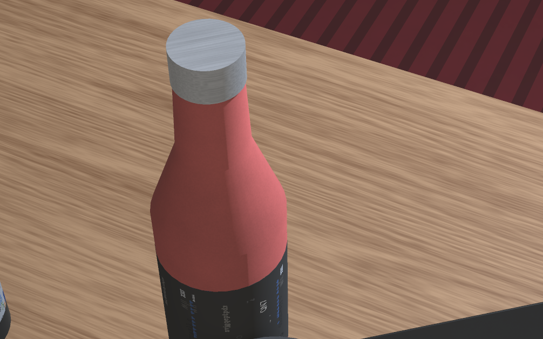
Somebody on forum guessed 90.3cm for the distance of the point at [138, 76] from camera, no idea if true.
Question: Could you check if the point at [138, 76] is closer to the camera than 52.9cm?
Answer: No

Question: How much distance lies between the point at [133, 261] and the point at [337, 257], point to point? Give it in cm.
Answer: 11.7cm

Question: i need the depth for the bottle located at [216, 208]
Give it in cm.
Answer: 46cm

